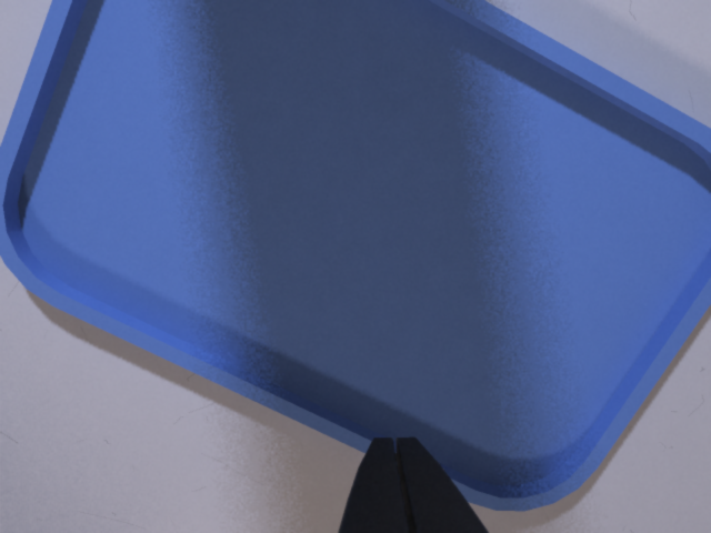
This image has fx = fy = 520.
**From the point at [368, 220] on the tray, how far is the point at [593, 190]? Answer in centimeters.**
8.9 centimeters

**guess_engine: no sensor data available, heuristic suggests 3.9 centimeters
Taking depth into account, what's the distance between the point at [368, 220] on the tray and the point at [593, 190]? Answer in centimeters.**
8.9 centimeters

